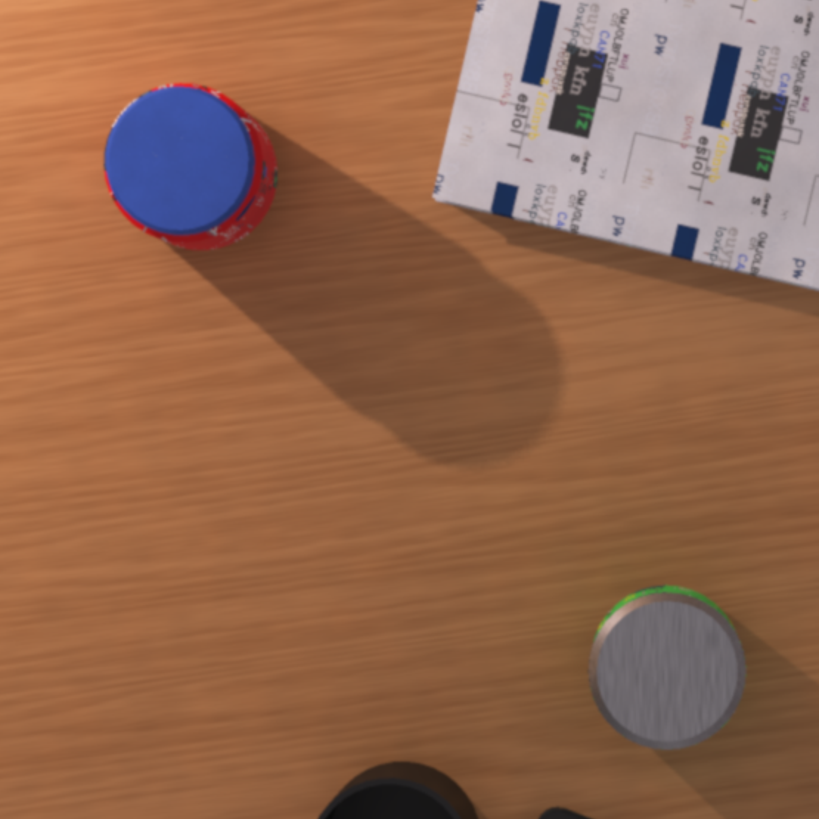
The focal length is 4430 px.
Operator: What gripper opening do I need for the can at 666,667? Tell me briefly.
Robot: About 0.07m.
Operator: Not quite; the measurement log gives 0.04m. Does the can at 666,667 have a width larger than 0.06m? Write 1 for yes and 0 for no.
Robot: 0
